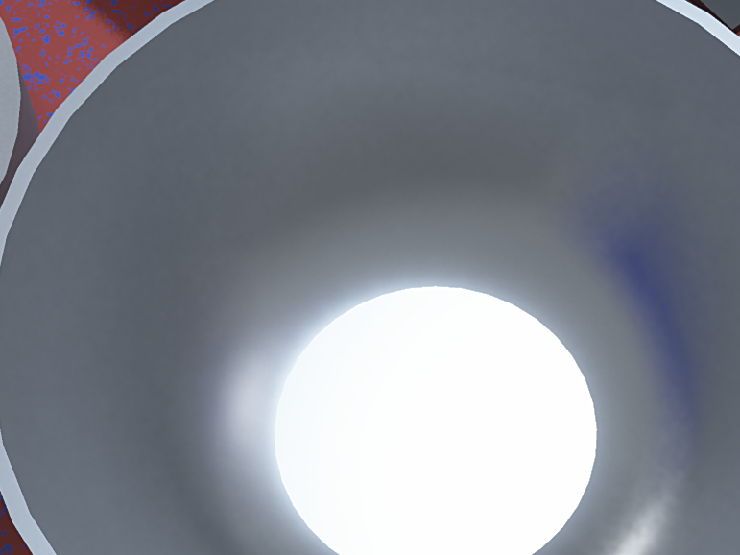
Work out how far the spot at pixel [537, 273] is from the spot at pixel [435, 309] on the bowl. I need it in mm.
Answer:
22
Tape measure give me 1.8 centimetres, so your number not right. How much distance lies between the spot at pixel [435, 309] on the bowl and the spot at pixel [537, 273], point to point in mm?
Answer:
18
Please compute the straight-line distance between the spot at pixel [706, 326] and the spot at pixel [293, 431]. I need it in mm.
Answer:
68
